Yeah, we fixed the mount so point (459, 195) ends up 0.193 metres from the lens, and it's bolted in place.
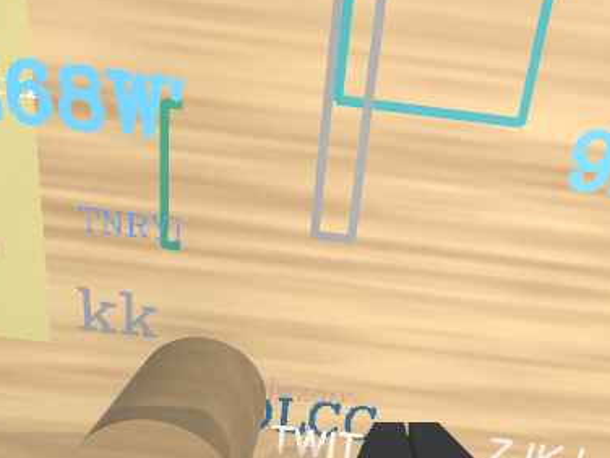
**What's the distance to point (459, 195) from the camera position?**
0.193 metres

